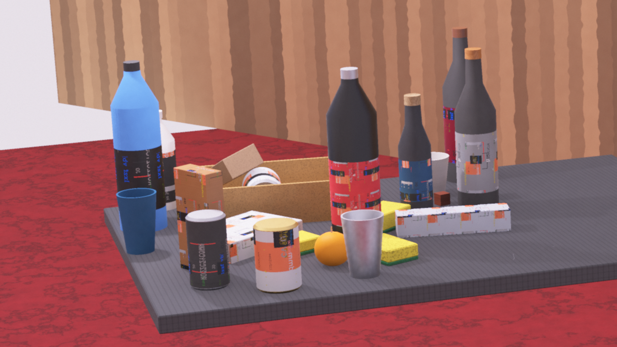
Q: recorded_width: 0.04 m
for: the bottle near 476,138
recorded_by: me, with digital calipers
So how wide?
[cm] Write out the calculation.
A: Real size = 4.0 cm (from the question)
Answer: 4.0 cm
